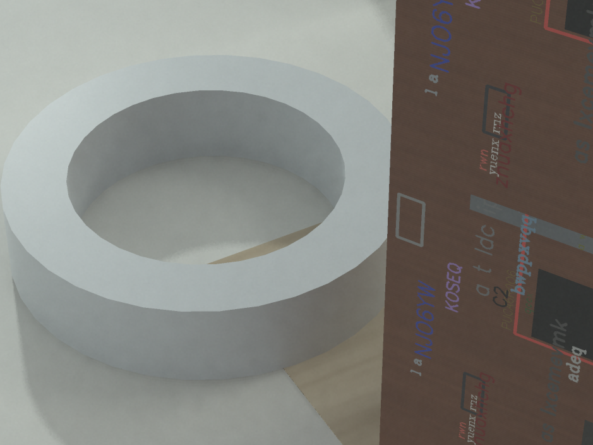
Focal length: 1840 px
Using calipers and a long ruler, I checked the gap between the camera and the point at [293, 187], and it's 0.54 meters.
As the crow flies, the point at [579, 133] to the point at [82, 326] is 0.17 meters.
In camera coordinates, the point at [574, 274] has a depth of 0.37 meters.
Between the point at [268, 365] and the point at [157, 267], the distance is 0.04 meters.
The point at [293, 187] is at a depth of 0.54 meters.
